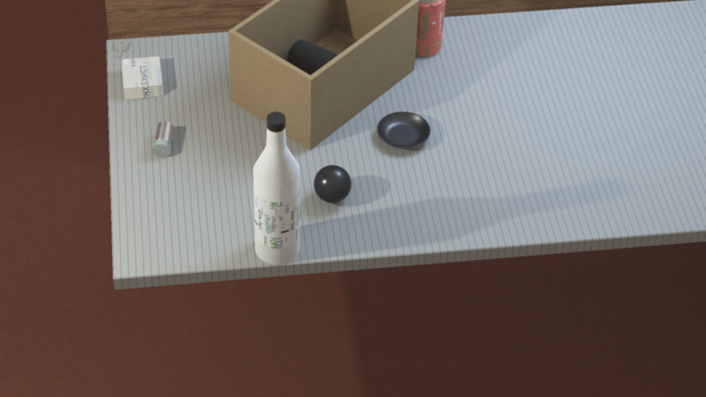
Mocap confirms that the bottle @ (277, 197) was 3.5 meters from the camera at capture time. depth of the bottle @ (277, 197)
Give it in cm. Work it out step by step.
Distance ≈ 350.0 cm (your figure)
So the depth is 350.0 cm.
